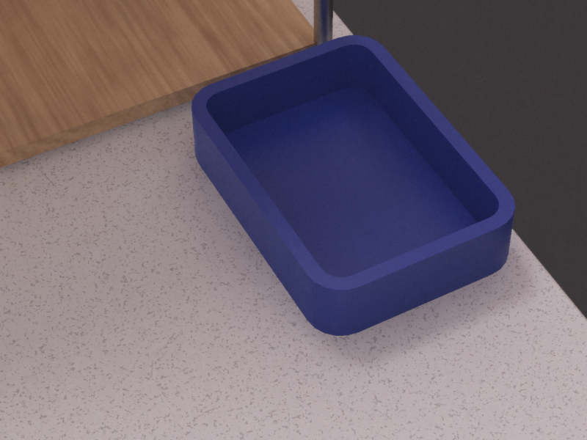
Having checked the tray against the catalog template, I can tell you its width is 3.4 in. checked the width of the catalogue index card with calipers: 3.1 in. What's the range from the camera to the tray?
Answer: It's 23.5 in away.
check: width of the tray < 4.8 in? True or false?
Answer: True.
